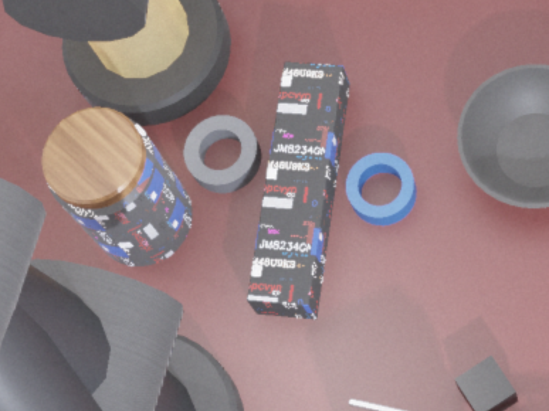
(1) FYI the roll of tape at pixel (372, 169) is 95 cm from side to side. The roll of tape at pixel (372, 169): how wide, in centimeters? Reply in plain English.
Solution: Roughly 4.8 cm. The 95 cm figure must have the wrong number or unit.
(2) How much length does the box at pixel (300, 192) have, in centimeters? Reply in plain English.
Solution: It comes to about 18.5 cm.
